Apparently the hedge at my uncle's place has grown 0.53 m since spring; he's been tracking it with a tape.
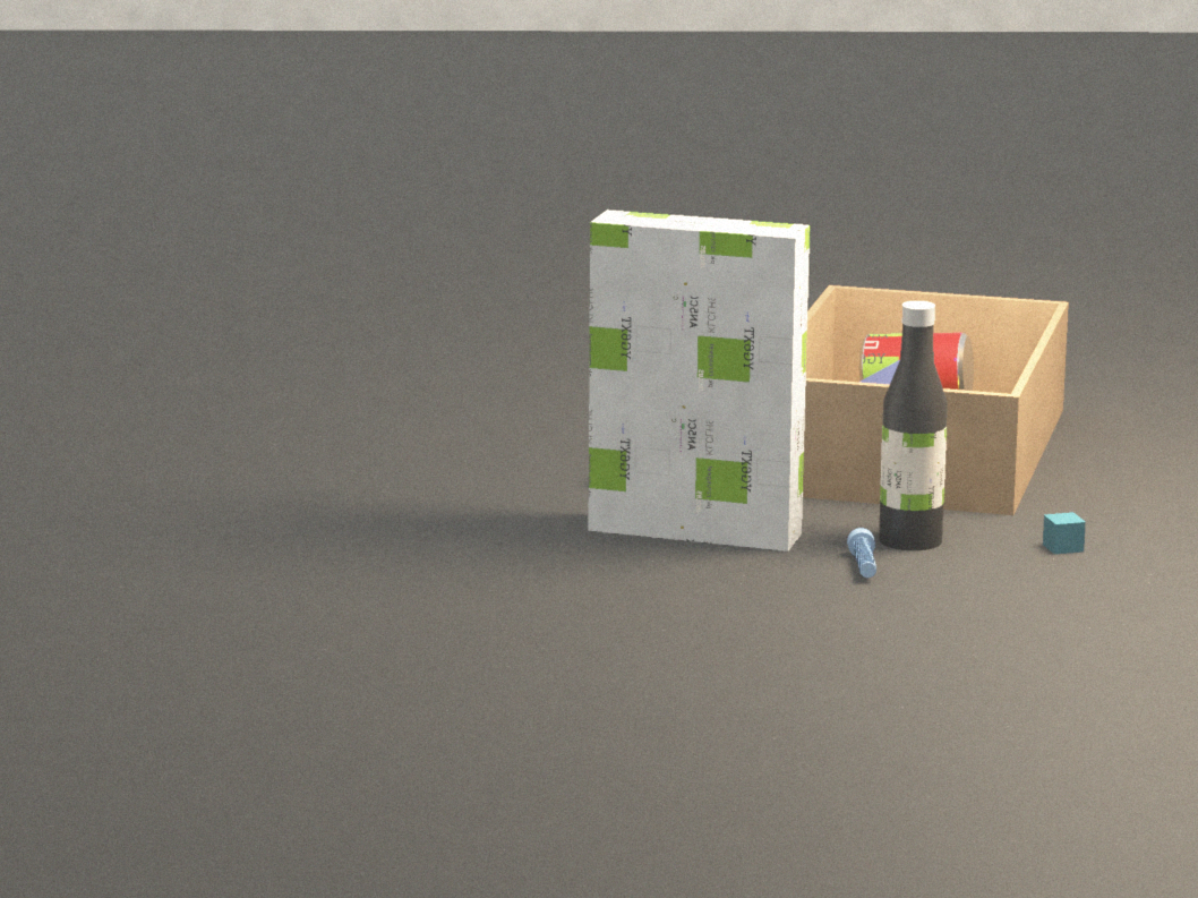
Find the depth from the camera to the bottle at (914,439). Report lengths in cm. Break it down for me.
Actual size ≈ 23.6 cm
Edge pixels: (910, 550), (918, 302)
Apparent size = √((918 − 910)² + (550 − 302)²) = 248 px
Focal length ≈ 3330 px
Distance from the camera = focal length × actual size / apparent size = 3330 × 23.6 / 248 = 316.9 cm
